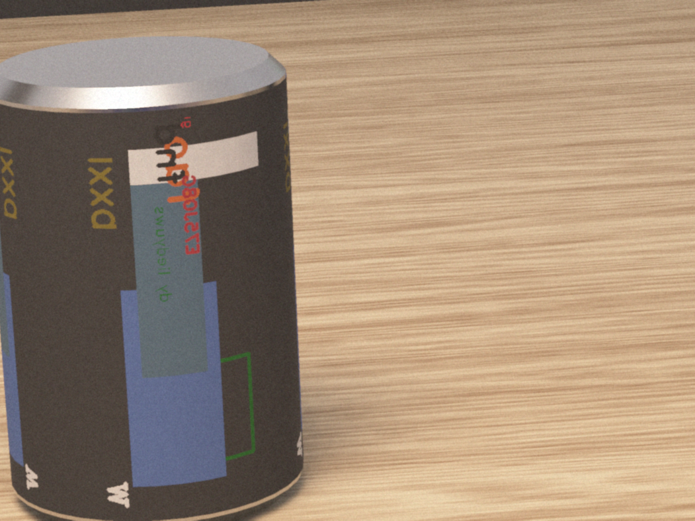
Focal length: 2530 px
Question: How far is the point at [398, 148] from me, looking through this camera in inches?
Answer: ~40 inches

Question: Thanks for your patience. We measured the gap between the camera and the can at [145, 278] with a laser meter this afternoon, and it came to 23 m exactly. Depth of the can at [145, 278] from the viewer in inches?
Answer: About 23 inches, going by the photo. Is 23 m a typo?

